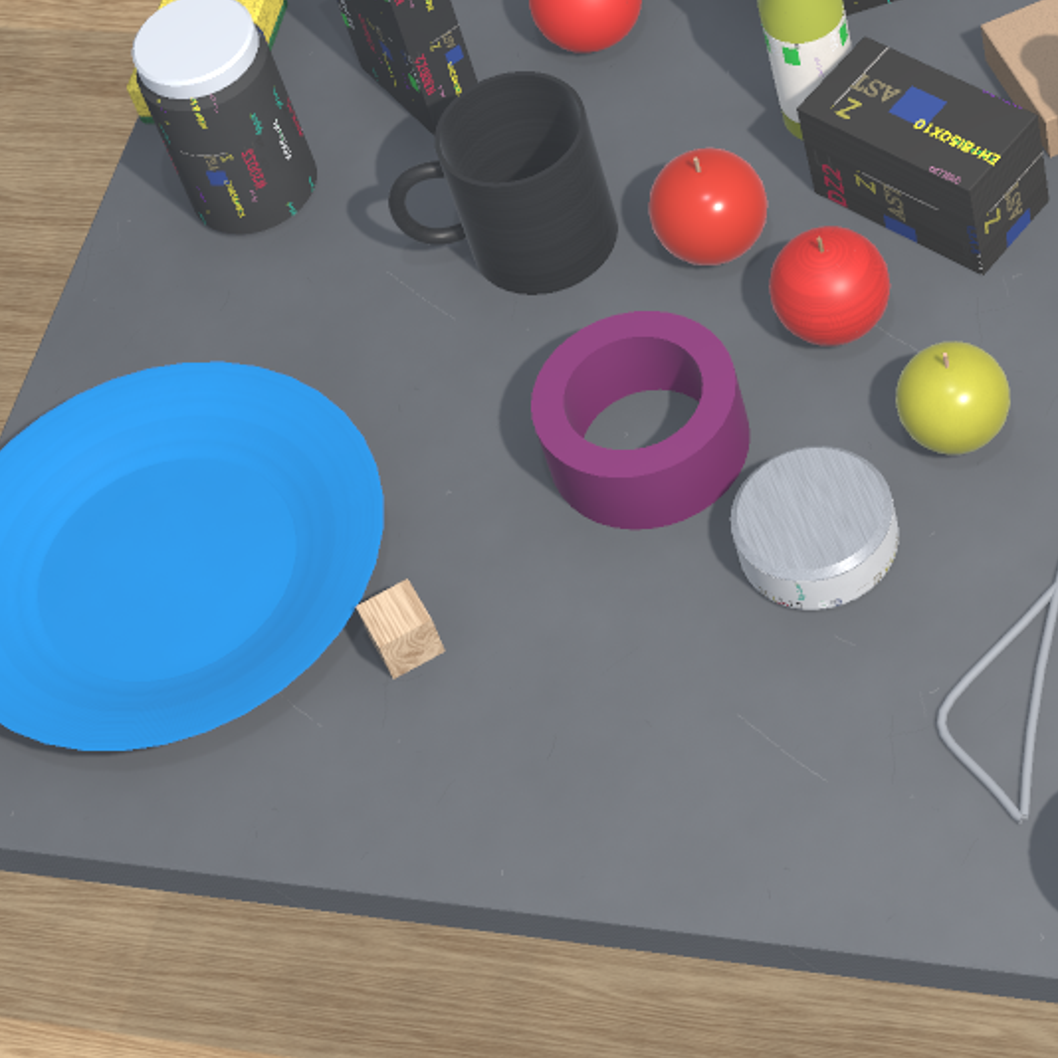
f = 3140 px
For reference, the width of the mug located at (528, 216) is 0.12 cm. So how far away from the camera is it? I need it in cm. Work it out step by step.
0.12 cm can't be right, so I'll go by the picture.
Actual size ≈ 12.4 cm
Edges: (439, 125), (613, 249)
Size in pixels = sqrt((613 - 439)^2 + (249 - 125)^2) = 214 px
Distance from the camera = focal length * actual size / size in pixels = 3140 * 12.4 / 214 = 181.9 cm
